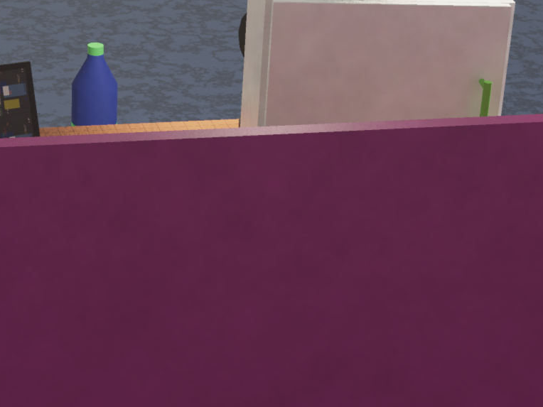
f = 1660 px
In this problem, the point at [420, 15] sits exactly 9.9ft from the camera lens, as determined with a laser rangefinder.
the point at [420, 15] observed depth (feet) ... 9.9
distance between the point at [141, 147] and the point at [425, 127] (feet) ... 1.2
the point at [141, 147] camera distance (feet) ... 6.7
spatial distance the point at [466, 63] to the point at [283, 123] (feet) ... 1.2
